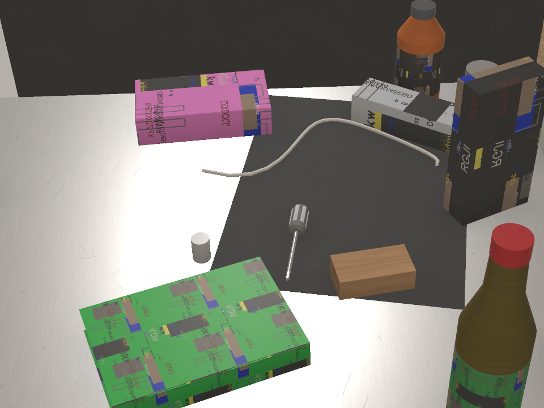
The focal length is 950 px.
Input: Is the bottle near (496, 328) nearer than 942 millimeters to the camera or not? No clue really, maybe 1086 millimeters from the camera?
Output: yes
